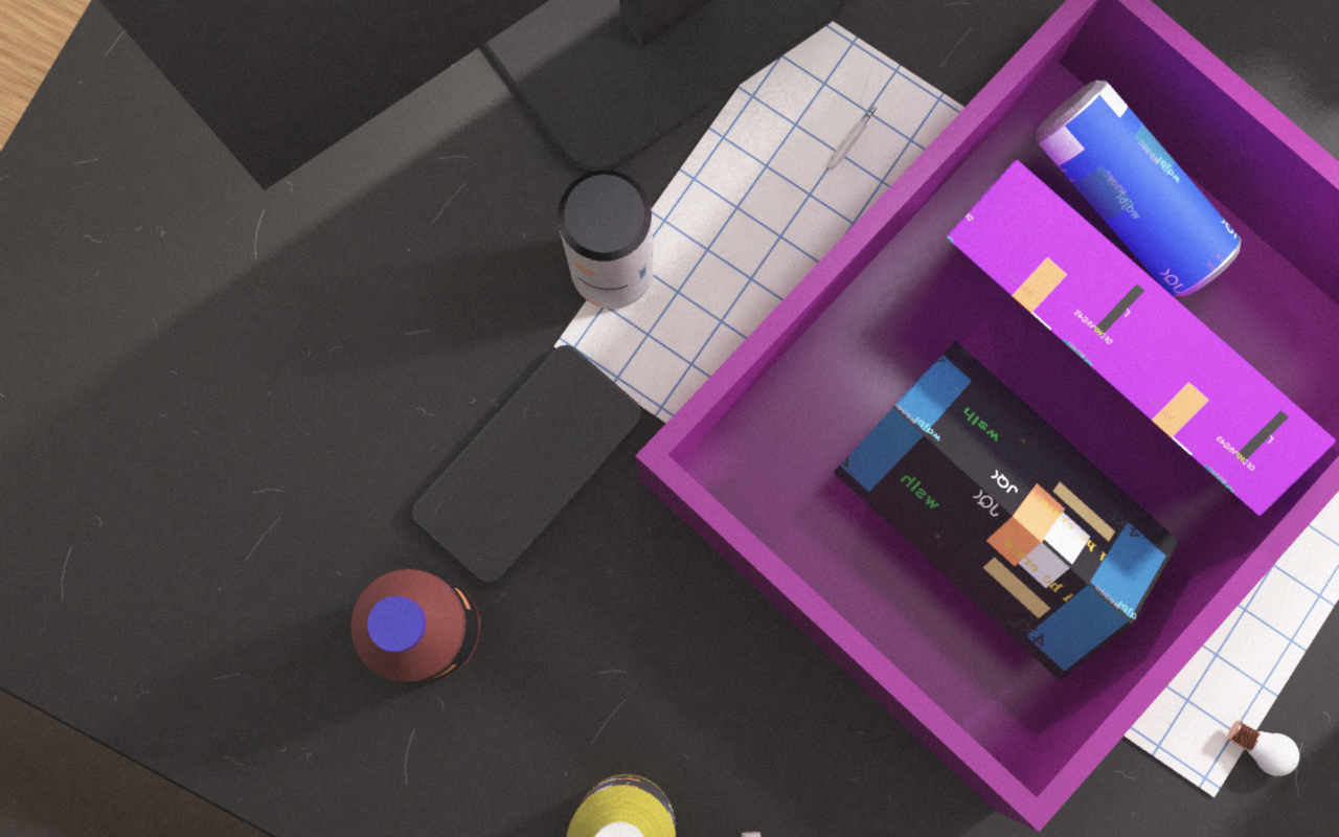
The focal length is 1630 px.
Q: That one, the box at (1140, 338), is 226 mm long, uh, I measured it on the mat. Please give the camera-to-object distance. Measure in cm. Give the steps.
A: True size = 22.6 cm (your figure)
Edge pixels: (981, 196), (1298, 478)
Size in the image = √((1298 − 981)² + (478 − 196)²) = 424 px
Distance from the camera = focal length × true size ÷ size in the image = 1630 × 22.6 ÷ 424 = 86.9 cm
